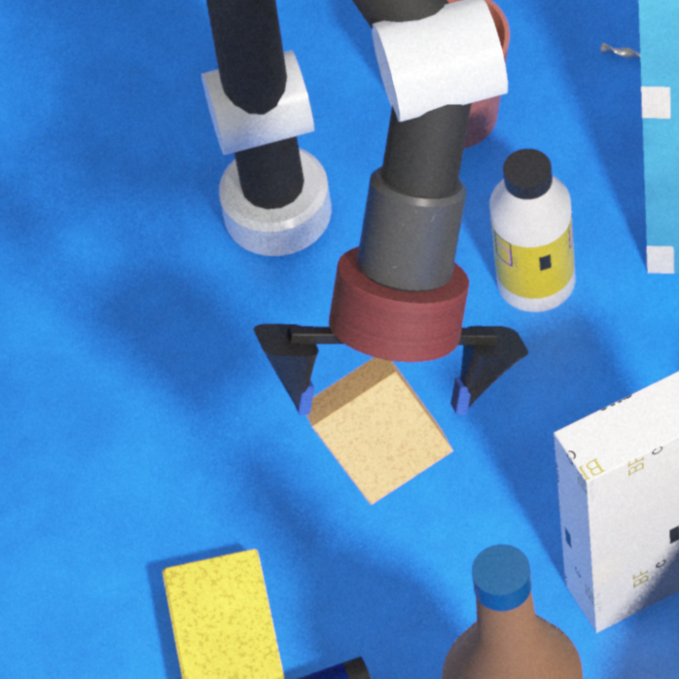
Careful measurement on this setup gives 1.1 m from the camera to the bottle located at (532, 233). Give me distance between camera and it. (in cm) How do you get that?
Depth ≈ 110.0 cm (given)
There's nothing to calculate: the depth is 110.0 cm.
